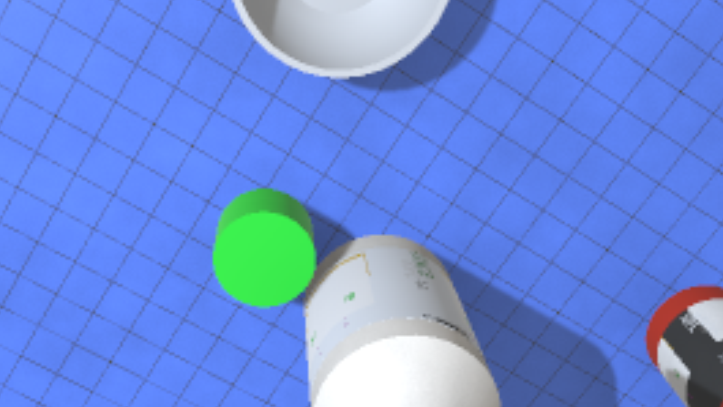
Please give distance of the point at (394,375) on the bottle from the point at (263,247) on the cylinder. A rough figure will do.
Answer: approx. 4 inches
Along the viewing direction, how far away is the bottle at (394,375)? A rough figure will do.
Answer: approx. 13 inches
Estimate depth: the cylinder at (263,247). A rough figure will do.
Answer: approx. 15 inches
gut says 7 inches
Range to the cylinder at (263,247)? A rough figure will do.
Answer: approx. 15 inches
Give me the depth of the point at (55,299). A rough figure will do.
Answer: approx. 17 inches
